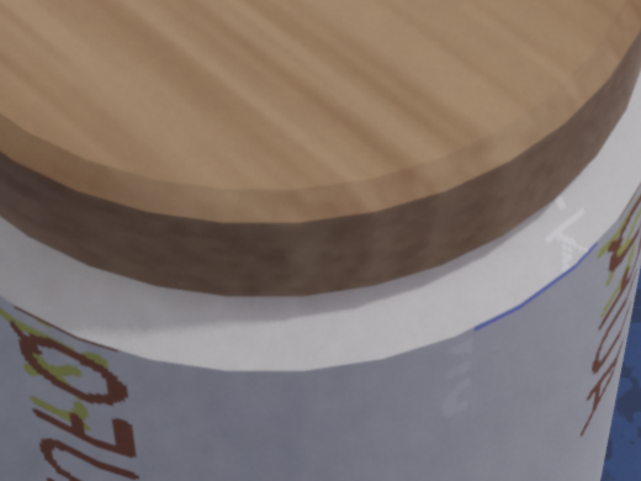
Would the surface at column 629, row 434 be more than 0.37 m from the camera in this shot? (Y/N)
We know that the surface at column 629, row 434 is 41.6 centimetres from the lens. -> Y
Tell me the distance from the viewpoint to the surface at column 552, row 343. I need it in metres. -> 0.282
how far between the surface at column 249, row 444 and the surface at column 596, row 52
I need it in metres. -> 0.064
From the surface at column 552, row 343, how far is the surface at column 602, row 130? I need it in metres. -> 0.031
